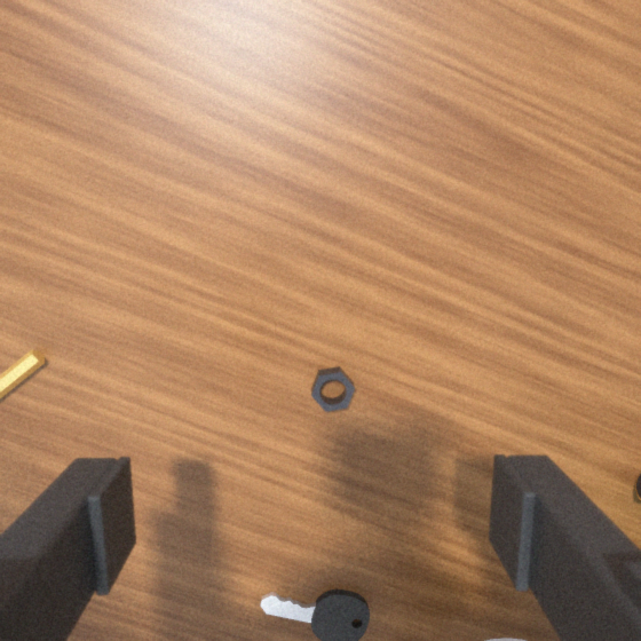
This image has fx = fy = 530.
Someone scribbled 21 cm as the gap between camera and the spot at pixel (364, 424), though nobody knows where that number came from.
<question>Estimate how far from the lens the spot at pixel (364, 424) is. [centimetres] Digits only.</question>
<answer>18.6</answer>
